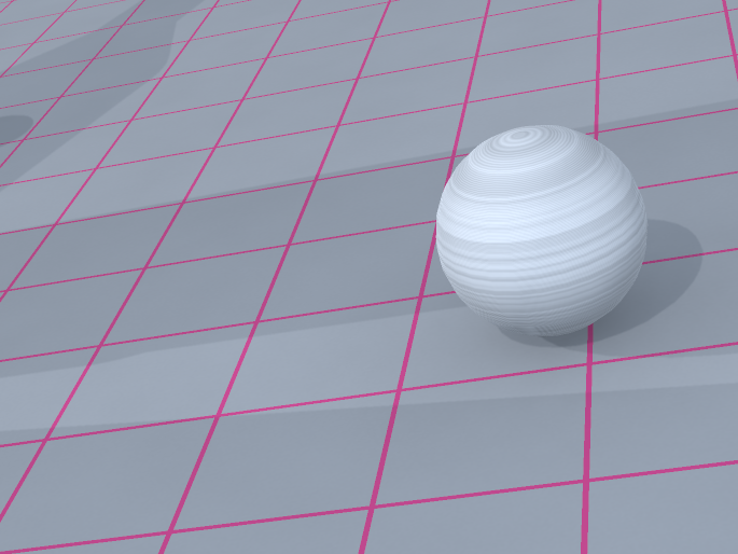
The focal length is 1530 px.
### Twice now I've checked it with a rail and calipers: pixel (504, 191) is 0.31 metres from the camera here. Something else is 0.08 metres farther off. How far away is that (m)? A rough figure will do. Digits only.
0.39

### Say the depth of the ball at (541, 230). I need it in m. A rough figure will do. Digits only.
0.31

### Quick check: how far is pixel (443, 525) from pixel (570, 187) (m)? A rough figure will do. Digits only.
0.07

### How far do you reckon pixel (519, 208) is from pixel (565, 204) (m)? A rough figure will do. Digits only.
0.01

